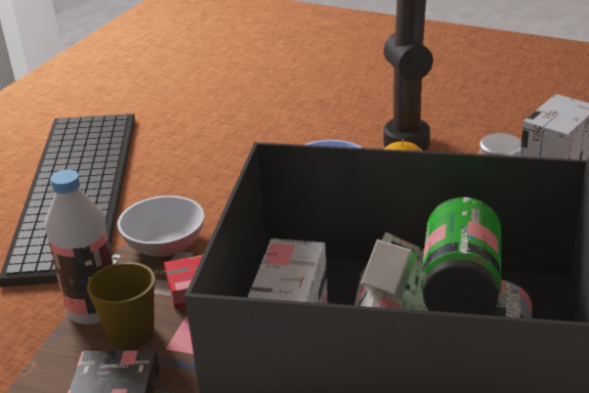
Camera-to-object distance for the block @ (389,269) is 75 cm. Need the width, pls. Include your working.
Distance ≈ 75.0 cm (from the question)
Endpoints: (369, 262), (408, 276)
Size in the image = √((408 - 369)² + (276 - 262)²) = 41 px
Focal length ≈ 930 px
True size = distance × size in the image / focal length = 75.0 × 41 / 930 = 3.3 cm
